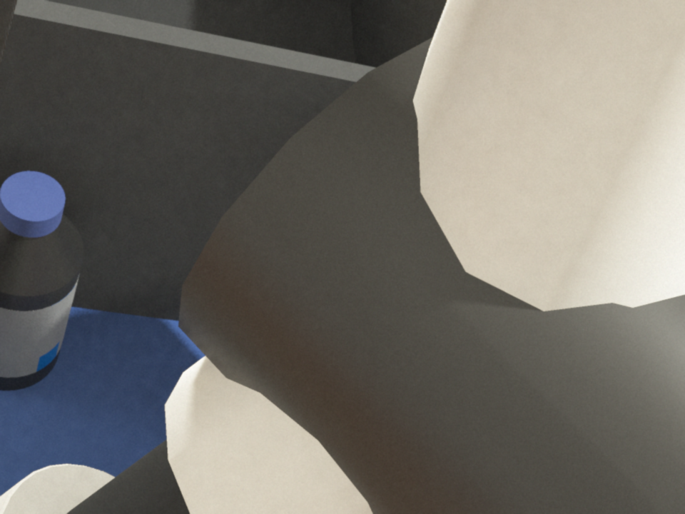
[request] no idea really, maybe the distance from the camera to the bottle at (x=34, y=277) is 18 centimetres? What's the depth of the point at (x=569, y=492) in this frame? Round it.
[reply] 23 centimetres.
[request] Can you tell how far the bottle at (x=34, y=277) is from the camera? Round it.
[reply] 57 centimetres.
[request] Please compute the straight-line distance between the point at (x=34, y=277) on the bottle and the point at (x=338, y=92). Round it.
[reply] 17 centimetres.
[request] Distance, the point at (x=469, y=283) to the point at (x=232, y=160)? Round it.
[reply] 37 centimetres.
